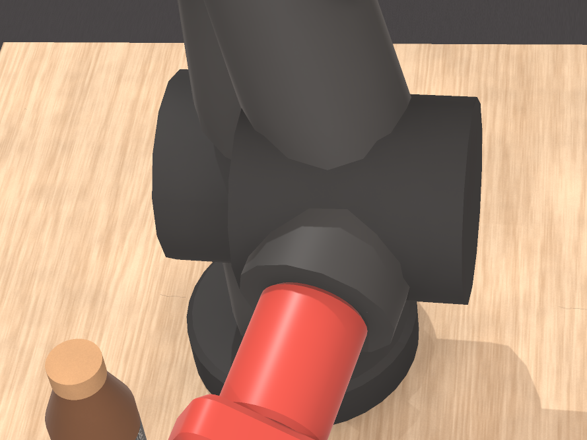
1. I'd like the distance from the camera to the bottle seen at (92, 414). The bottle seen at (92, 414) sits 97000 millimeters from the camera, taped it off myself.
97000 millimeters can't be right. It looks like about 848 millimeters.
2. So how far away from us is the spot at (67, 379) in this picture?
833 millimeters.
